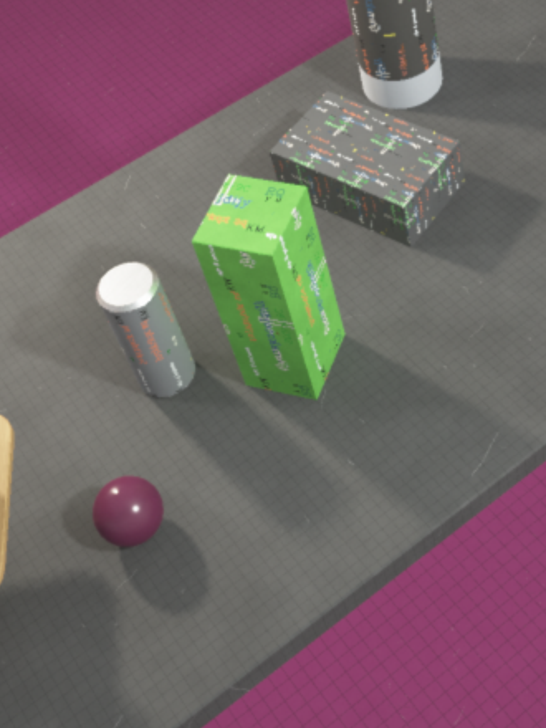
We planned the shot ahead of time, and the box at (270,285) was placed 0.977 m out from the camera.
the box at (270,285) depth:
0.977 m
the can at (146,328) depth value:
1.054 m
